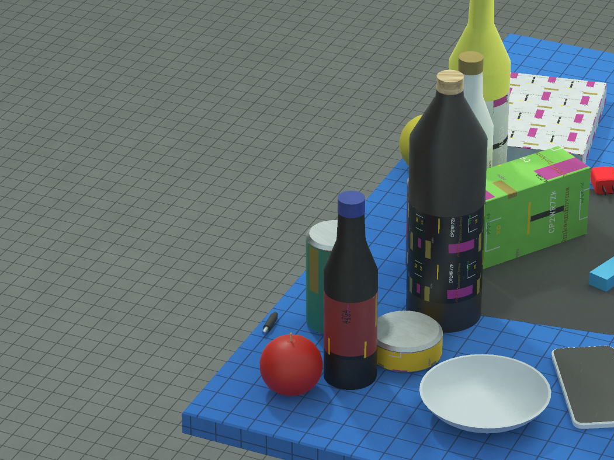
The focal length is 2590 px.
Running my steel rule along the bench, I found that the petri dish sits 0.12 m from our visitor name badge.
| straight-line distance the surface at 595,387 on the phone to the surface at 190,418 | 0.45 m. |
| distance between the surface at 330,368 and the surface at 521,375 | 0.21 m. |
